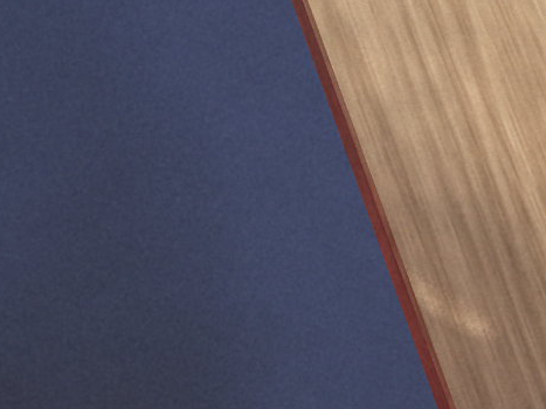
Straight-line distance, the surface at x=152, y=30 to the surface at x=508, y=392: 1014 millimeters.
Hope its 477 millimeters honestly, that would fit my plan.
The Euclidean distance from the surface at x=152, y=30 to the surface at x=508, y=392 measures 1014 millimeters.
